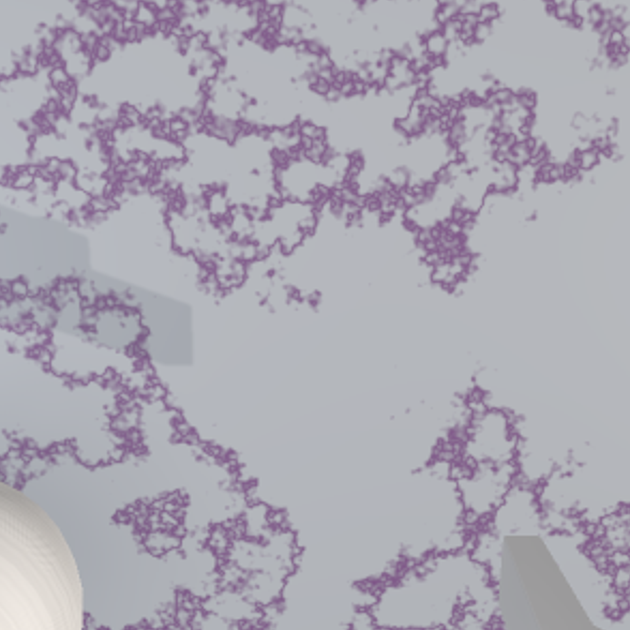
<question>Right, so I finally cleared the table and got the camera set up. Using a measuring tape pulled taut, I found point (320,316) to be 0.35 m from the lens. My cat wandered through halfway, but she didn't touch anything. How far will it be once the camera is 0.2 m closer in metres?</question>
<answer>0.15</answer>
